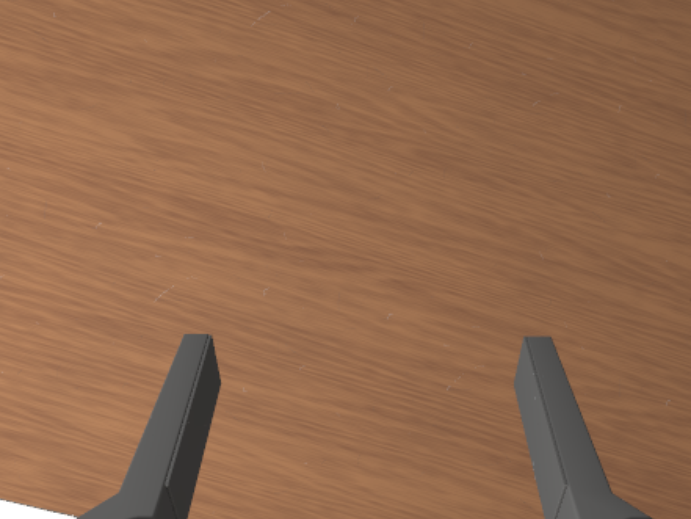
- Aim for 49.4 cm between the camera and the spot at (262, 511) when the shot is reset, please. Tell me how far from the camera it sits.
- Approximately 39.9 cm
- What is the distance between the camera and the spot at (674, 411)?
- Approximately 41.3 cm
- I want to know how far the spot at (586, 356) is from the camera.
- Approximately 41.5 cm
